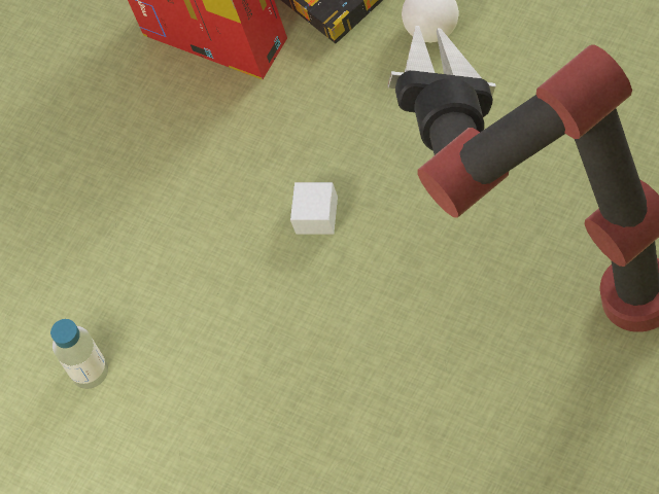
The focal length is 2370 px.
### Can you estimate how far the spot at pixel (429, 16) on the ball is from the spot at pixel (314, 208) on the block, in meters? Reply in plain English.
Measured point to point, the spot at pixel (314, 208) on the block and the spot at pixel (429, 16) on the ball are 0.27m apart.

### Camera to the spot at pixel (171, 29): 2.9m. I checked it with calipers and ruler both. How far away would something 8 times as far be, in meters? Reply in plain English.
That would be 23.2m.

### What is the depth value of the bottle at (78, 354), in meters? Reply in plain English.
The camera sees the bottle at (78, 354) at a depth of 2.68m.

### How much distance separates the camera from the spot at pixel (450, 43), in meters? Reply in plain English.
The depth of the spot at pixel (450, 43) is 2.61m.

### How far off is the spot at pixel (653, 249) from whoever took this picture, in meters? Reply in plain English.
The camera is separated from the spot at pixel (653, 249) by 2.54m.

